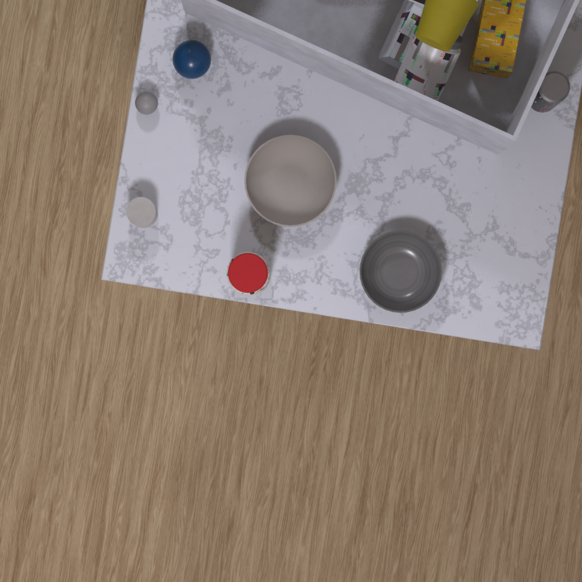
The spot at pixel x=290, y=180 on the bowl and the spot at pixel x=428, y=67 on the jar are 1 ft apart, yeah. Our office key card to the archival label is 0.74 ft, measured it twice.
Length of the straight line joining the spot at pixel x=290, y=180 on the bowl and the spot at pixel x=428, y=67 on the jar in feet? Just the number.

1

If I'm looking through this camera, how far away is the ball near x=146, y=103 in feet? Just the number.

8.8

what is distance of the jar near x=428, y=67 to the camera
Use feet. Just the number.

8.5

